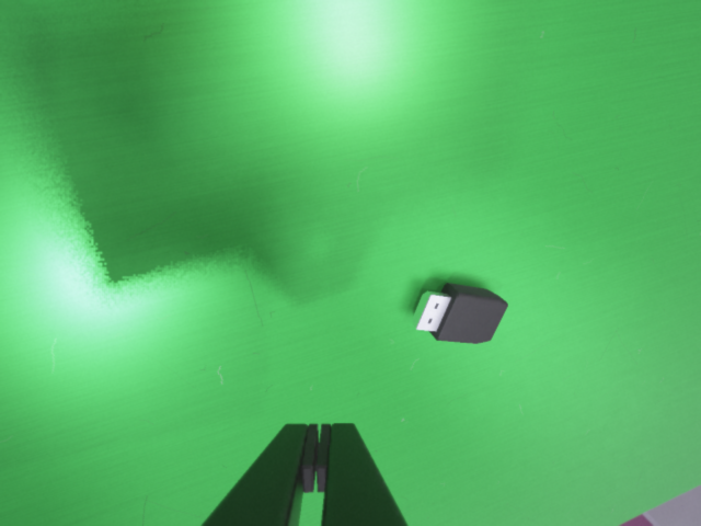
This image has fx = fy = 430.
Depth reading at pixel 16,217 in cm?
10.4 cm
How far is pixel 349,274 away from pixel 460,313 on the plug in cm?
4.3 cm
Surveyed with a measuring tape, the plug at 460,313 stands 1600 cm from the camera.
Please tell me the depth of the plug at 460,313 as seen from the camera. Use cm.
Roughly 15.3 cm. The 1600 cm figure must have the wrong number or unit.
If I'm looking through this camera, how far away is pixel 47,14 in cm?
8.9 cm
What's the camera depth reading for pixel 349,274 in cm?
14.2 cm
